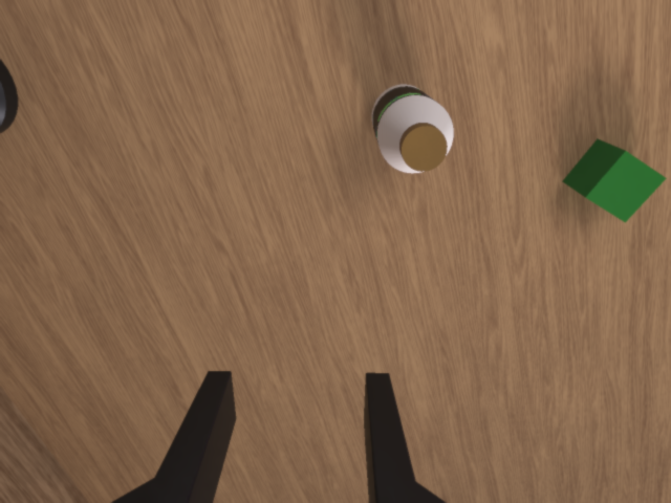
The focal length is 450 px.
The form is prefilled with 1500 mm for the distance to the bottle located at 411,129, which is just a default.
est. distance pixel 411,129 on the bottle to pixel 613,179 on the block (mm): 210
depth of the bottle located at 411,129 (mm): 295
